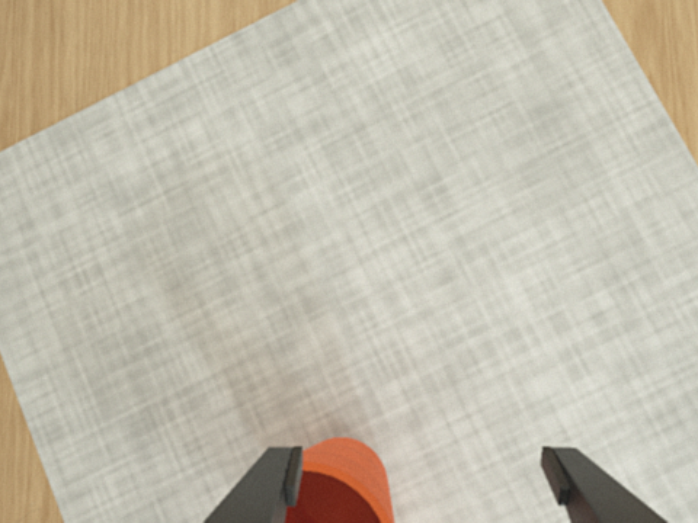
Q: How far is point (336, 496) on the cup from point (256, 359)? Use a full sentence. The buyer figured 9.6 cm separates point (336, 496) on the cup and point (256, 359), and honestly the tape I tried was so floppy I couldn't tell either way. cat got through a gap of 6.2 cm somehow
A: A straight line from point (336, 496) on the cup to point (256, 359) would be 7.9 cm long.
